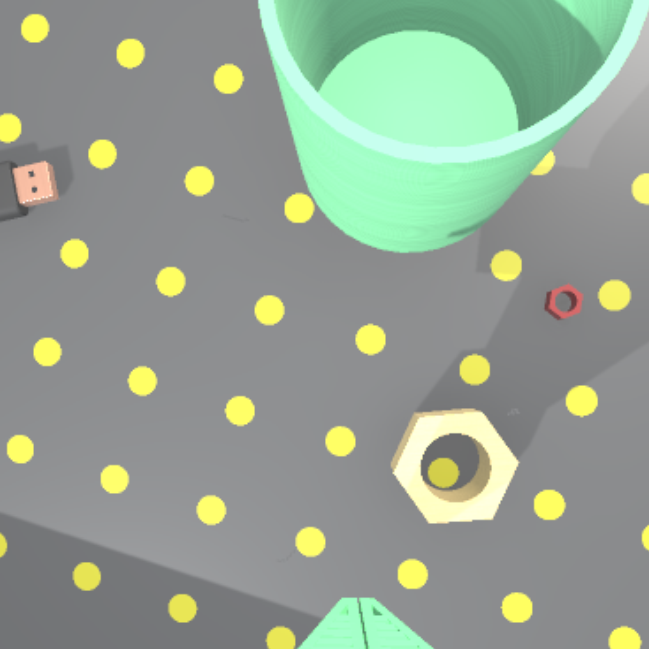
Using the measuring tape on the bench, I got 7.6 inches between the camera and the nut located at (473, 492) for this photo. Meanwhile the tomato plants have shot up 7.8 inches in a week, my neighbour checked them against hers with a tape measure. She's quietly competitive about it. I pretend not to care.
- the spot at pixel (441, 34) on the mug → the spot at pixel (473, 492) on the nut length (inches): 6.3
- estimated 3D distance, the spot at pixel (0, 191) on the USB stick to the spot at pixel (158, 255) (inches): 2.4
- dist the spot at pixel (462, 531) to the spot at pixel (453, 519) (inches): 0.9
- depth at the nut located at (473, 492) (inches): 7.6
